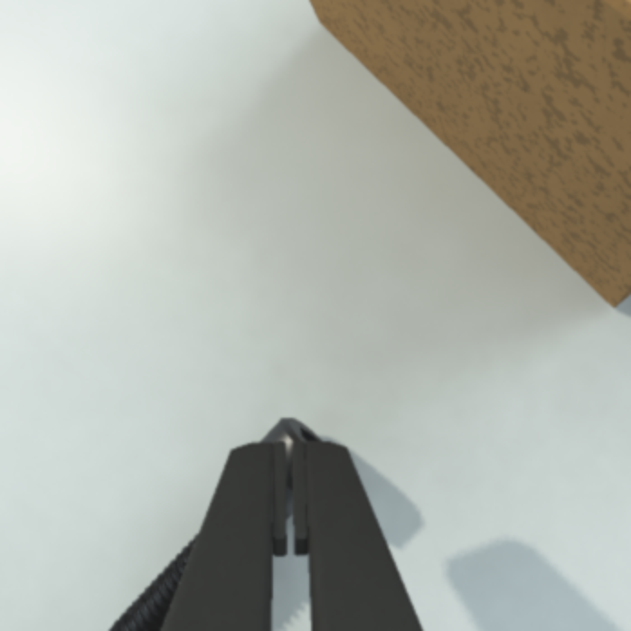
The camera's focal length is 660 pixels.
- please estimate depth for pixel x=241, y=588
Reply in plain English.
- The depth of pixel x=241, y=588 is 0.093 m.
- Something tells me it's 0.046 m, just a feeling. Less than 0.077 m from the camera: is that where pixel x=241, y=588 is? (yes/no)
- No.
